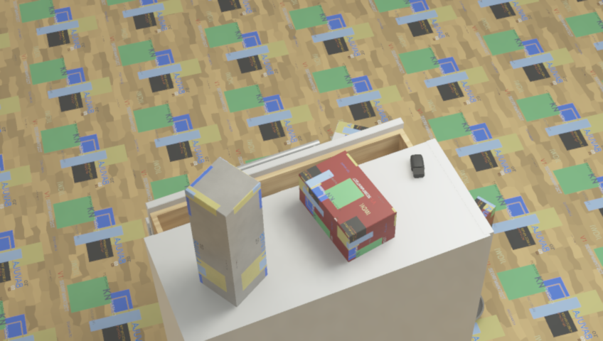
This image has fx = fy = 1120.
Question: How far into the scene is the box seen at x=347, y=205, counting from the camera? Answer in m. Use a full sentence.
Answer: Measured from the camera, the box seen at x=347, y=205 is 1.56 m away.

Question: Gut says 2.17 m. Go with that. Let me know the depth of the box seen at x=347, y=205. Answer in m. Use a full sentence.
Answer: The box seen at x=347, y=205 sits 1.56 m from the camera.

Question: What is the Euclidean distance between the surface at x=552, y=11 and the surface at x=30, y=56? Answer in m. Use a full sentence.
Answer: The vector from the surface at x=552, y=11 to the surface at x=30, y=56 has a length of 1.17 m.

